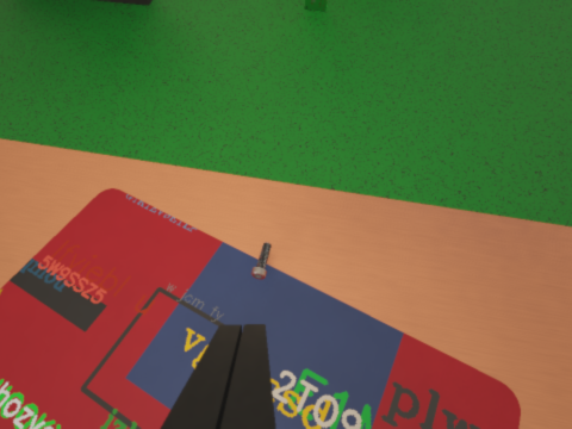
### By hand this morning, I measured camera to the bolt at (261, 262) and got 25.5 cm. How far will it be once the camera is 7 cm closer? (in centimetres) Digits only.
18.5

